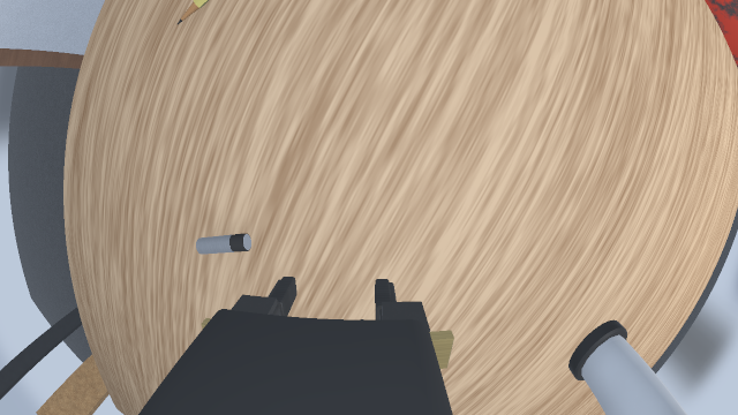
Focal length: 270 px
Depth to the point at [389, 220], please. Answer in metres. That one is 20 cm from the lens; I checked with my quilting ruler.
0.2 m.
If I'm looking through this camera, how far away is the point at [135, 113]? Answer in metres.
0.183 m.
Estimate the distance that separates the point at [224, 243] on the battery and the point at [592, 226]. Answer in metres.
0.324 m.
